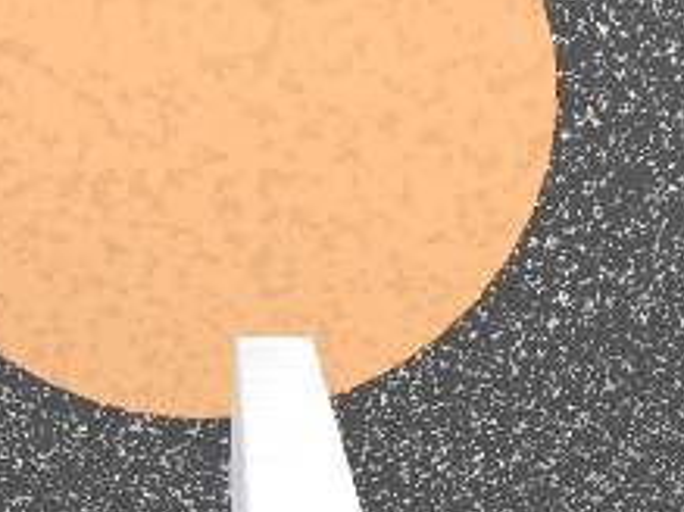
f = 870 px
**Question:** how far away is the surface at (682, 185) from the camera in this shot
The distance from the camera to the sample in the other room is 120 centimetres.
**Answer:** around 14.4 centimetres

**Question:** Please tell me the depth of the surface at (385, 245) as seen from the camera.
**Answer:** around 13.5 centimetres

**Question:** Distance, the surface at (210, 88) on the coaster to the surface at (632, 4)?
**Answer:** around 6.6 centimetres

